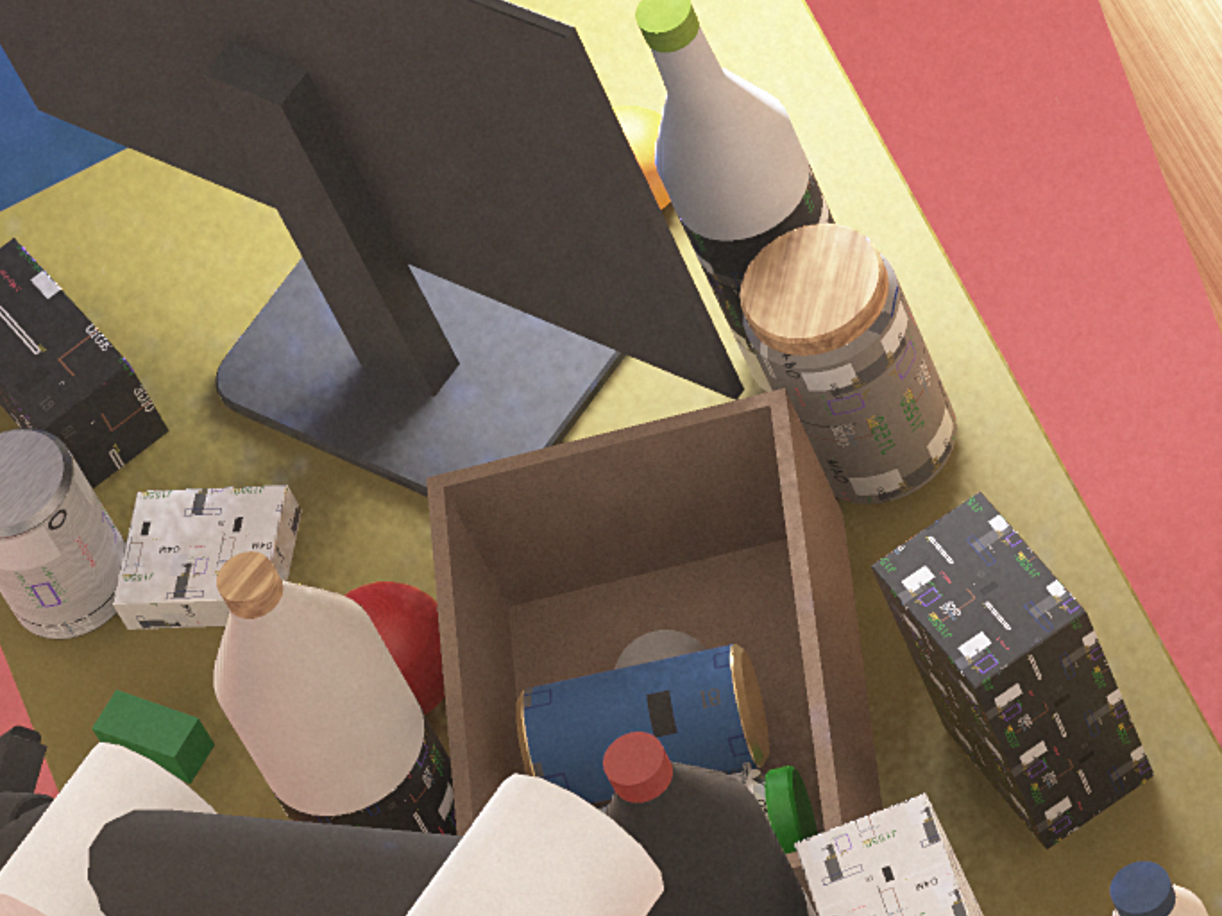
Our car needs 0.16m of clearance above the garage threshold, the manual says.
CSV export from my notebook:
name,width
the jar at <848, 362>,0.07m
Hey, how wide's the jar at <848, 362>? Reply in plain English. 0.07m, going by the figure you gave.
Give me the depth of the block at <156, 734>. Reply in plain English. The depth is 3.26m.
